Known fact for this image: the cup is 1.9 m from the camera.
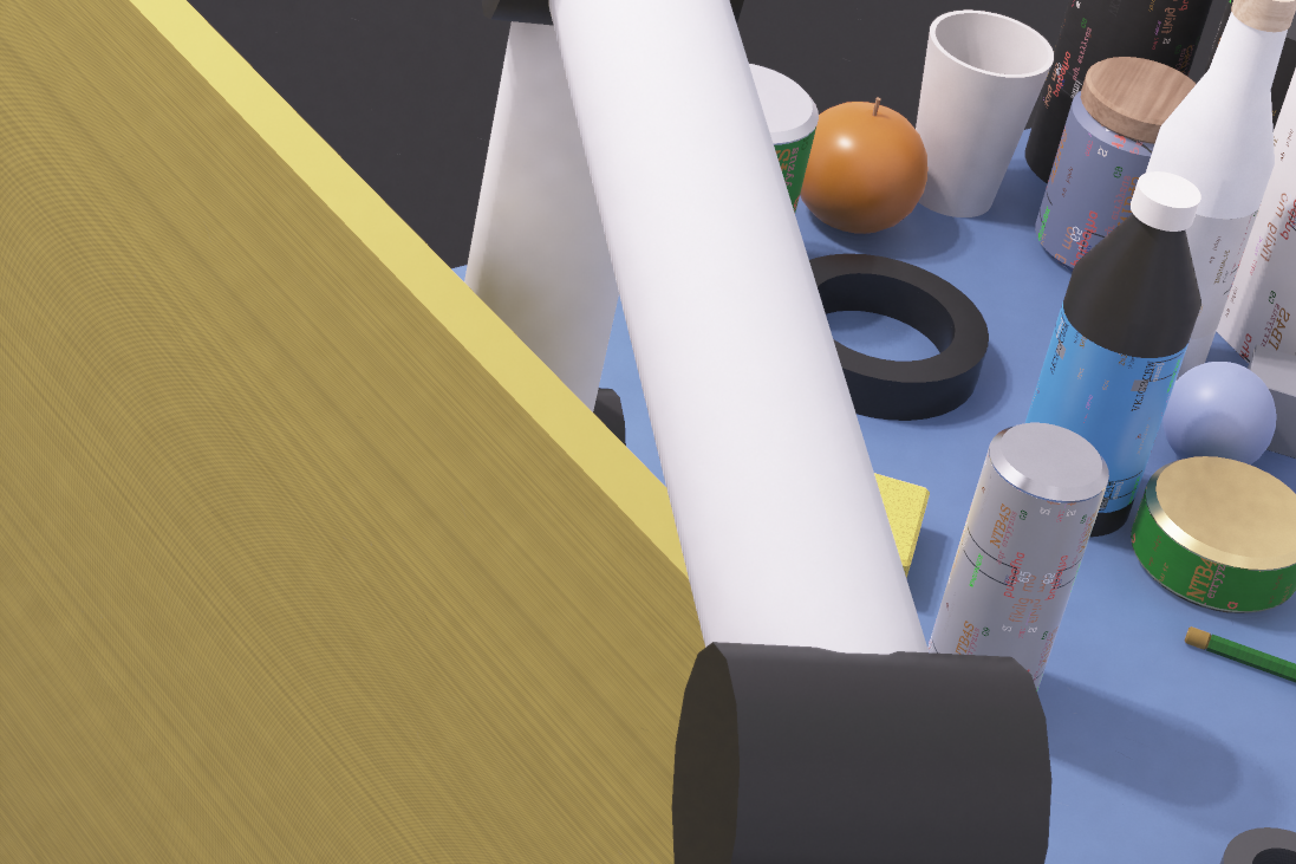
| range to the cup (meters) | 1.9 |
